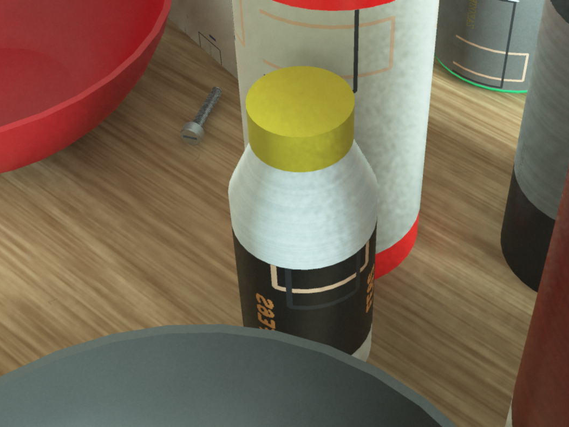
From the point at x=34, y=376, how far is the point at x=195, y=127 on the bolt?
Approximately 16.5 centimeters
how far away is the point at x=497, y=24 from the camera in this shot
Approximately 40.6 centimeters
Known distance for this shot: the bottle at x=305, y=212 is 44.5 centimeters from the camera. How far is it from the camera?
44.5 centimeters
